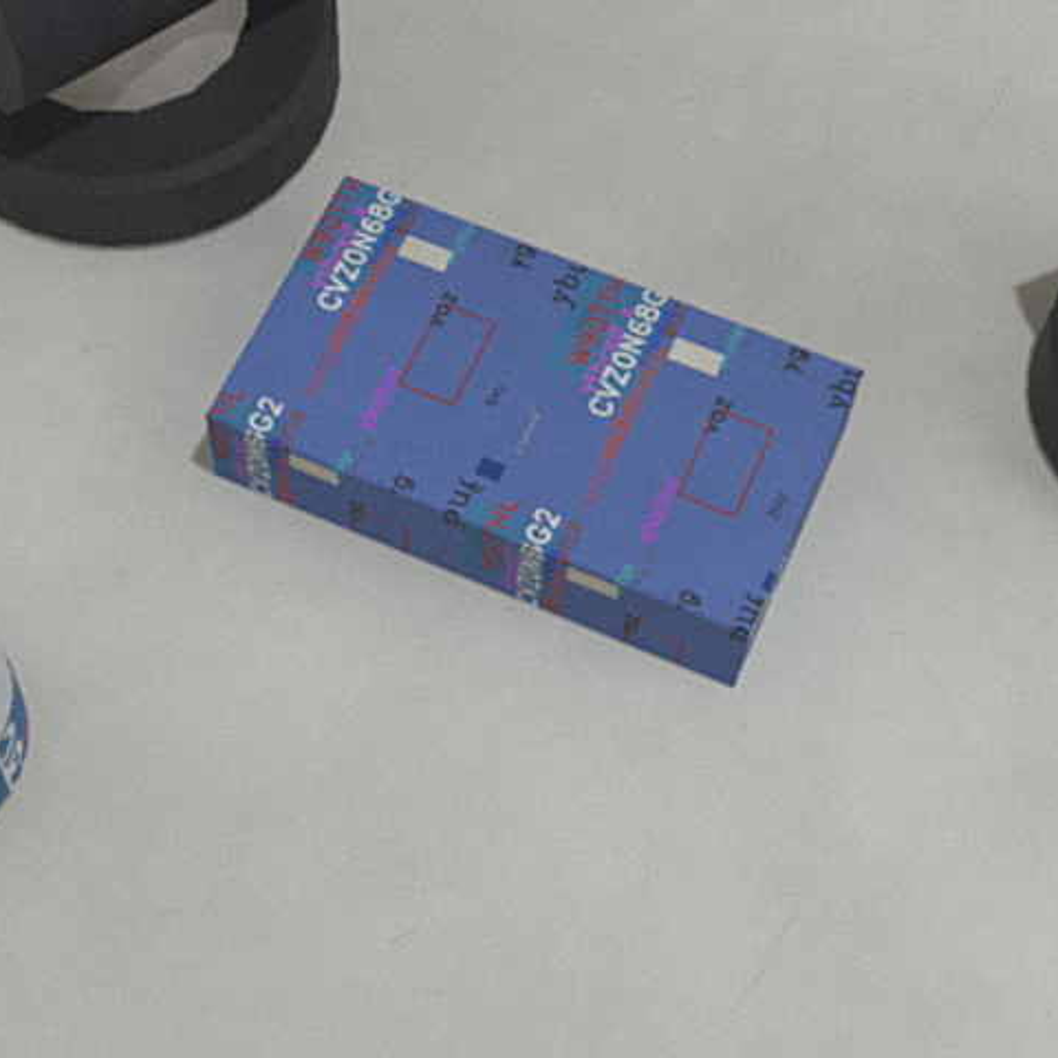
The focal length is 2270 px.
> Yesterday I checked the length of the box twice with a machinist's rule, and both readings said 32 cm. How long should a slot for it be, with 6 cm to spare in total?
38 cm
